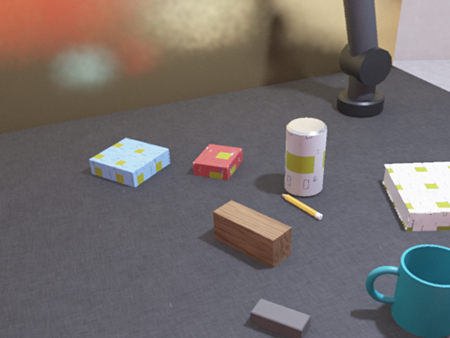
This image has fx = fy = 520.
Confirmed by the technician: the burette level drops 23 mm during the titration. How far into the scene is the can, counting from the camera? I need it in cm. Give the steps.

Actual size: about 6.3 cm
Edge pixels: (286, 157), (324, 158)
Size in the image = sqrt((324 - 286)^2 + (158 - 157)^2) = 38 px
Distance from the camera = focal length * actual size / size in the image = 520 * 6.3 / 38 = 86.2 cm
